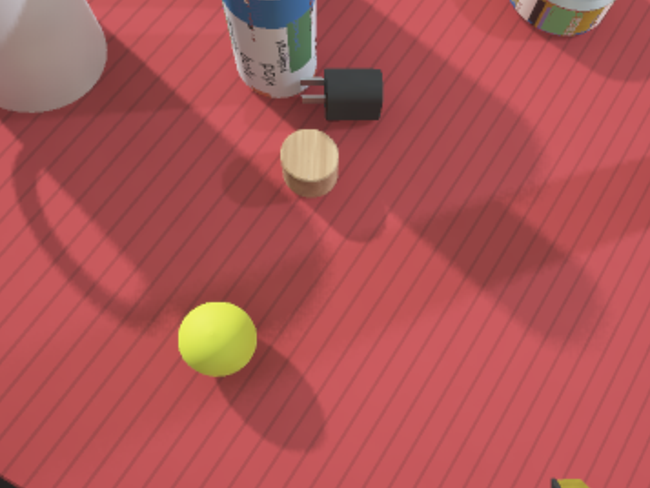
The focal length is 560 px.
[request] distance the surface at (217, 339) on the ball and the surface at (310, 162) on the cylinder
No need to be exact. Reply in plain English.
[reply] 12 centimeters
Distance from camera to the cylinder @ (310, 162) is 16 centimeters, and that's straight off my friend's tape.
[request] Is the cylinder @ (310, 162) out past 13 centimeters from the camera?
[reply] Yes
